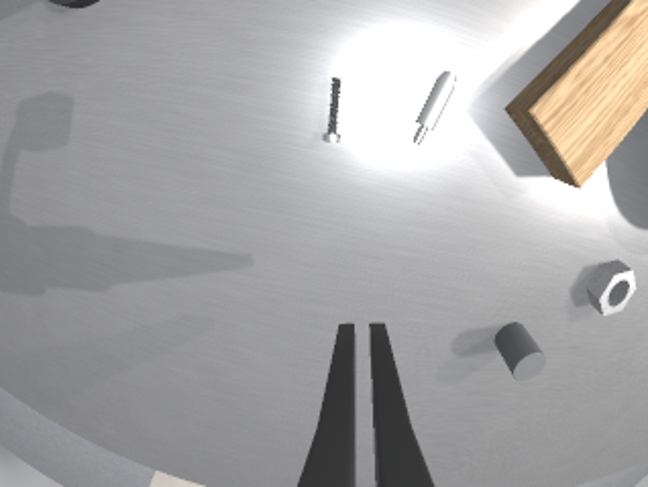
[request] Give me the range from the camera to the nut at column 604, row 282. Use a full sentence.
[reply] The nut at column 604, row 282 has a depth from the camera of 20.1cm.
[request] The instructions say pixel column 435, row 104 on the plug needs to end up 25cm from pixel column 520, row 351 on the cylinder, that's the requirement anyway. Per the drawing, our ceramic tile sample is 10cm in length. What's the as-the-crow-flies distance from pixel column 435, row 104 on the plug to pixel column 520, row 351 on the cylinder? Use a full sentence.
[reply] Pixel column 435, row 104 on the plug and pixel column 520, row 351 on the cylinder are 17.4cm apart.
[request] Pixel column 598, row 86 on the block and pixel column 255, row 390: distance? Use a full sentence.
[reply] The straight-line distance between pixel column 598, row 86 on the block and pixel column 255, row 390 is 32.7cm.
